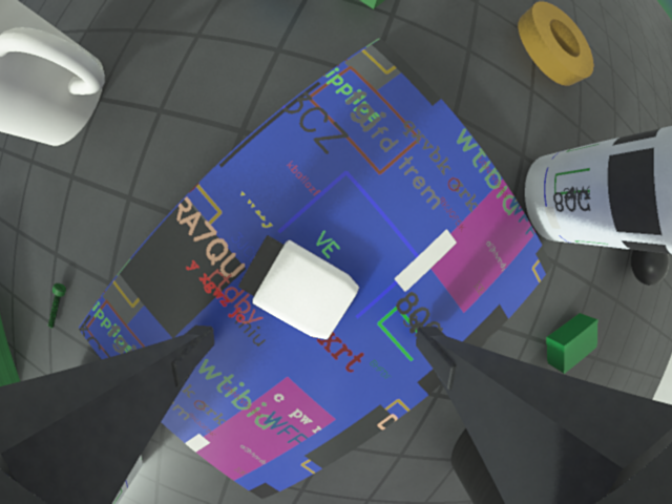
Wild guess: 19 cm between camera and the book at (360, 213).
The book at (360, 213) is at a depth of 13 cm.
